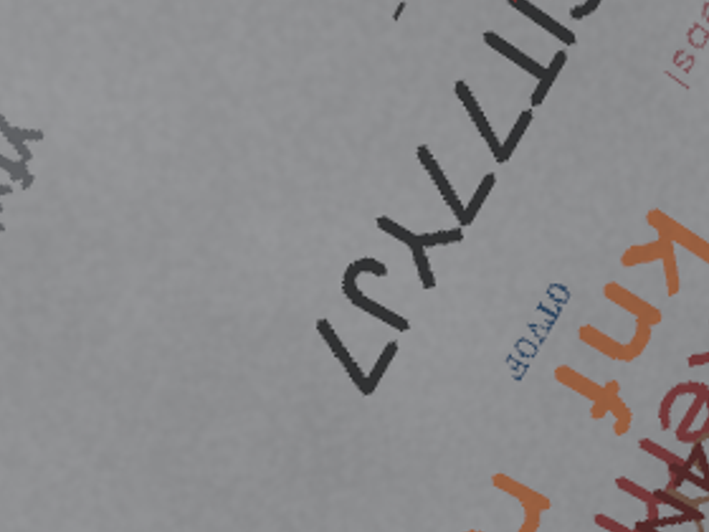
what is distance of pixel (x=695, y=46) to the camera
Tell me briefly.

Somewhere near 9 centimeters.

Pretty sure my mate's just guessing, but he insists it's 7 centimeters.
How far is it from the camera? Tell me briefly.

Roughly 9 centimeters.

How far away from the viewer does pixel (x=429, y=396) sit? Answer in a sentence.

The camera is 9 centimeters from pixel (x=429, y=396).

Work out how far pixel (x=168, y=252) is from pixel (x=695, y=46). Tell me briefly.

Roughly 3.7 centimeters.

